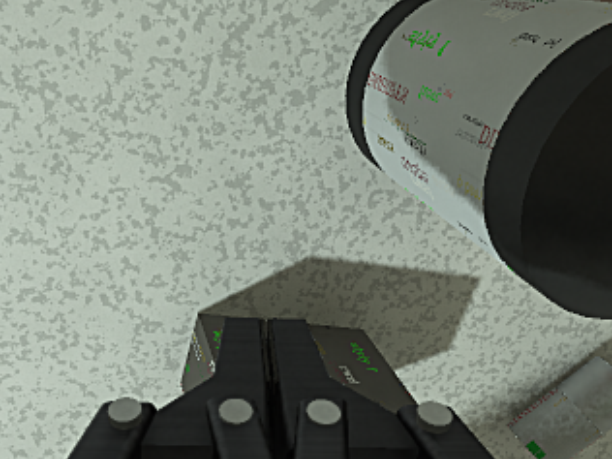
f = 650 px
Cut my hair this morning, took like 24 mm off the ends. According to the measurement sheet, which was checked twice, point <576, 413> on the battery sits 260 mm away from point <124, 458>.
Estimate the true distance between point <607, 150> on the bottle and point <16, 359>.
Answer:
Approx. 195 mm
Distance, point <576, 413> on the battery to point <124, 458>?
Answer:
260 mm
